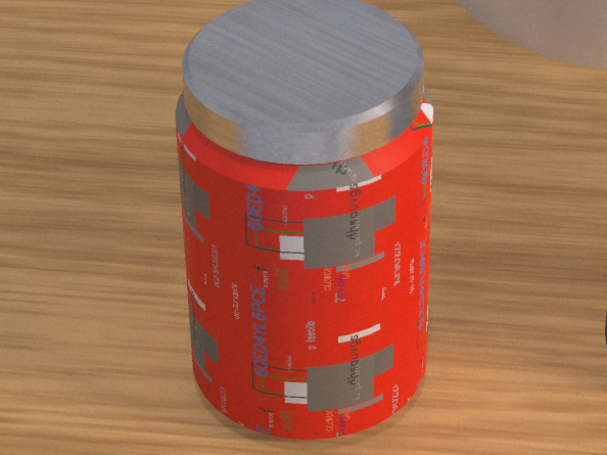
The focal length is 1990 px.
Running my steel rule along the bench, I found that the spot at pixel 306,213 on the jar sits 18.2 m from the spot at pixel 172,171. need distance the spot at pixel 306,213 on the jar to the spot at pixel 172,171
It looks closer to 18.2 cm, so I'd double-check that 18.2 m.
